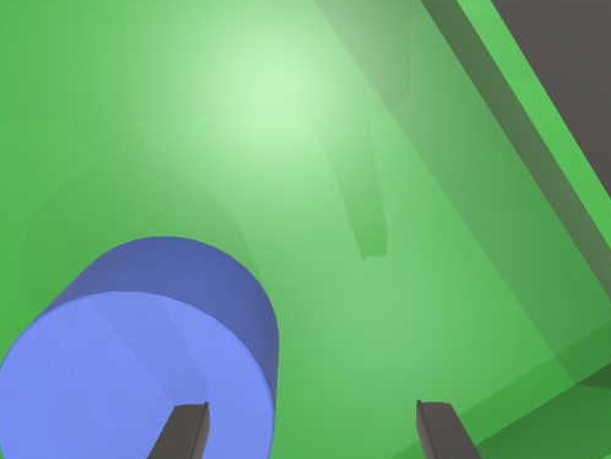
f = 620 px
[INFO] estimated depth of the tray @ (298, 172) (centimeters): 16
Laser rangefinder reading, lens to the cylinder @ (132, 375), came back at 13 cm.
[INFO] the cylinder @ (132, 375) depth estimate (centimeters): 13
